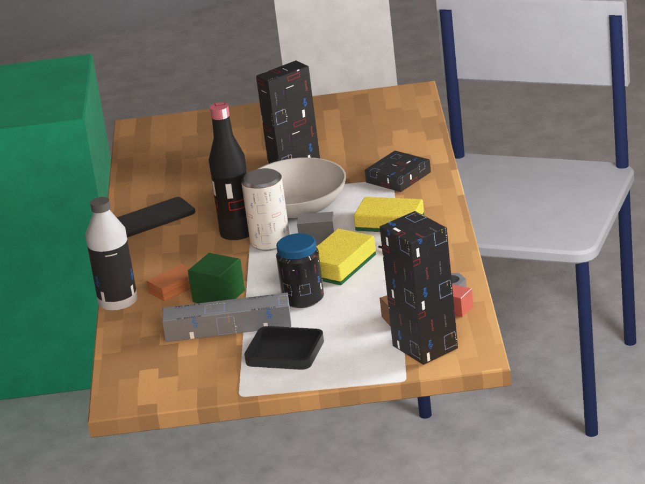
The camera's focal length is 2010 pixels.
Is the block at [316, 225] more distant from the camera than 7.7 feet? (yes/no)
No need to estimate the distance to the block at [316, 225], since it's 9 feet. Yes.
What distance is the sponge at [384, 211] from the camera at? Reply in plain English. It's 9.1 feet away.
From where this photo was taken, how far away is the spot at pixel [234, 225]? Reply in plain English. It's 9.1 feet away.
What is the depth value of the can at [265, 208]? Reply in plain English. 8.9 feet from the camera.
